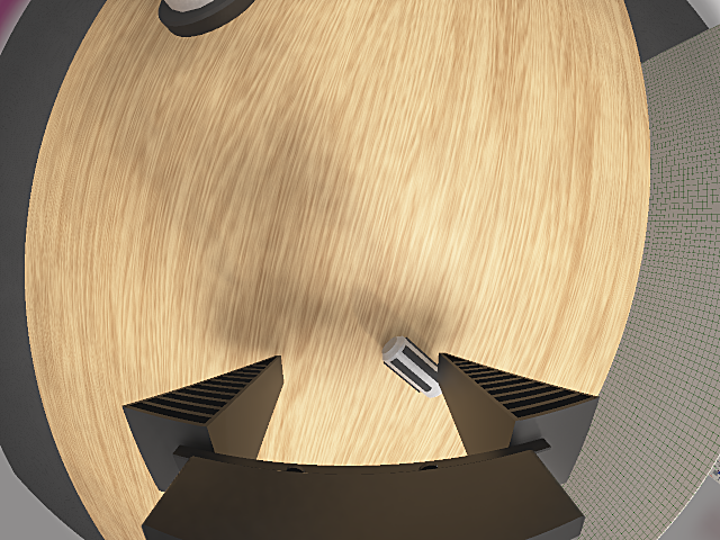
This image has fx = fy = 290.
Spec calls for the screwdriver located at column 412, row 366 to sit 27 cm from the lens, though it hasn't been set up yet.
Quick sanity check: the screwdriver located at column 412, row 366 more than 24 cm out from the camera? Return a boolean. false
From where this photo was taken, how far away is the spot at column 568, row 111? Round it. 16 cm
